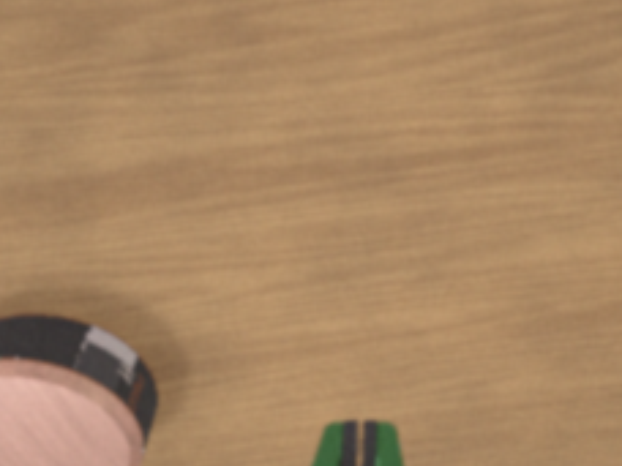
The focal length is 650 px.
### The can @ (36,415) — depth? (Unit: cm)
25.9

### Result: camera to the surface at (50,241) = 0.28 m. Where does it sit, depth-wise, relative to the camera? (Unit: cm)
28

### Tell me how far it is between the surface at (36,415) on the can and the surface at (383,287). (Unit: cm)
14.9

